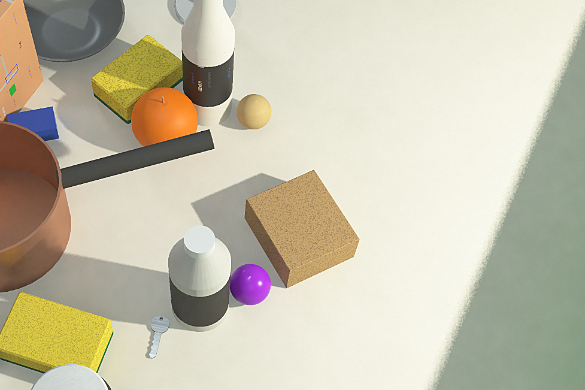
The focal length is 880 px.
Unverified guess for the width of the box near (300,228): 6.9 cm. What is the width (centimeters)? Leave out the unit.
9.7
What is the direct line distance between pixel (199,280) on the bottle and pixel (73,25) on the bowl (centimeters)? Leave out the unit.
47.1
